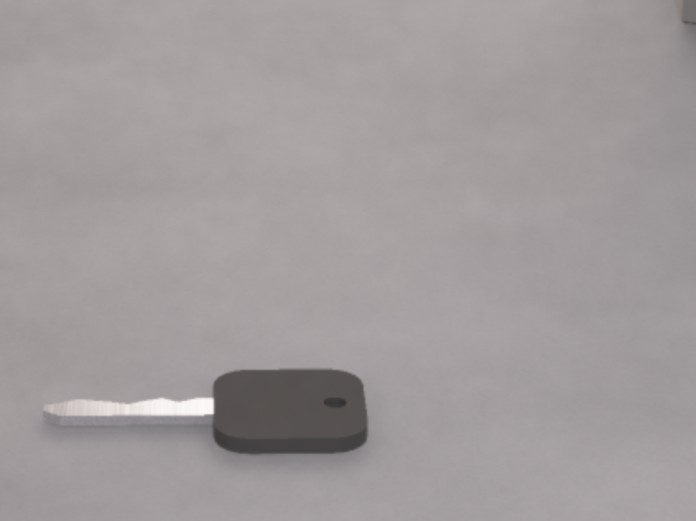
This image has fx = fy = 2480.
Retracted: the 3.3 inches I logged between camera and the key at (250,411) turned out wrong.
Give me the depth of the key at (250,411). About 16.8 inches.
